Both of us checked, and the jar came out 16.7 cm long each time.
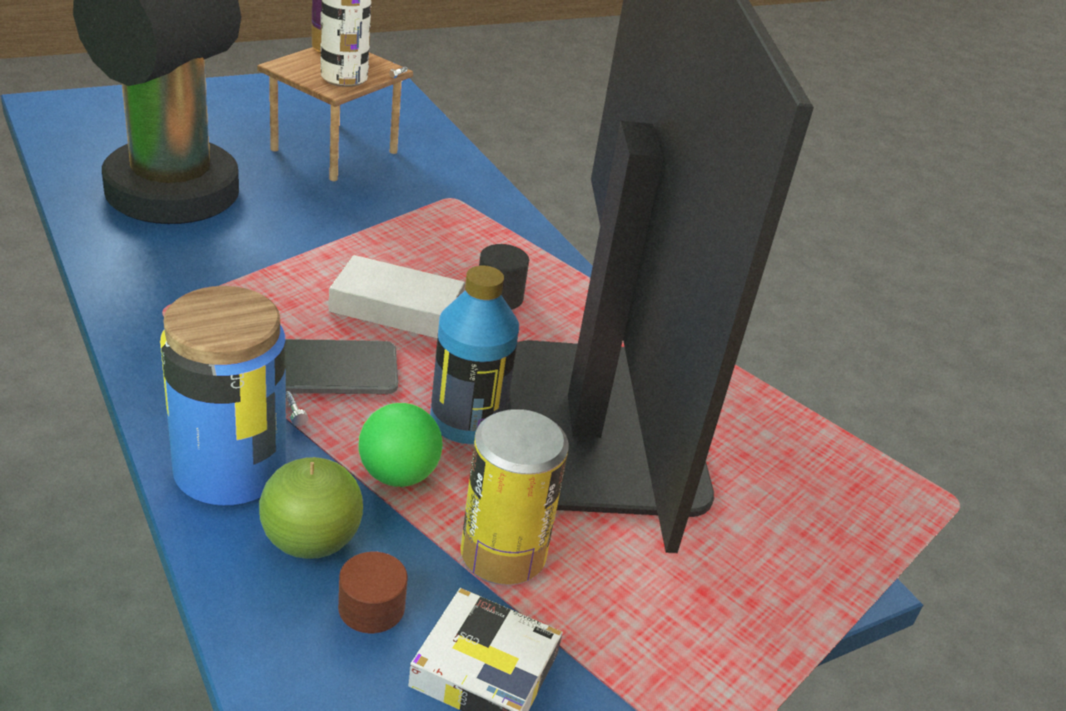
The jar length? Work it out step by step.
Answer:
Real size = 16.7 cm (your figure)
So the length is 16.7 cm.
